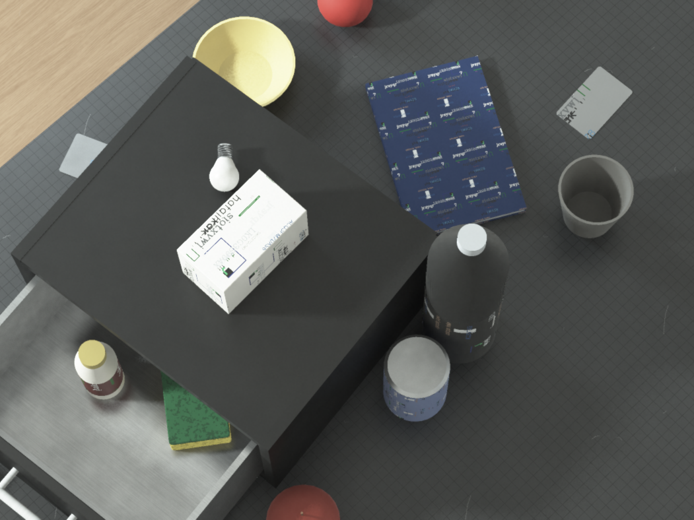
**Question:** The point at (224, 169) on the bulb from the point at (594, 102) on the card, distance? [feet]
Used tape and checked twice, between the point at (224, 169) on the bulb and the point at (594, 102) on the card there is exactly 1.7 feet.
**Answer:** 1.7 feet.

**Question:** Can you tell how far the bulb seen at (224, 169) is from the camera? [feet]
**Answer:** 6.9 feet.

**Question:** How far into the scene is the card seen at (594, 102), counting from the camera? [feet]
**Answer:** 7.8 feet.

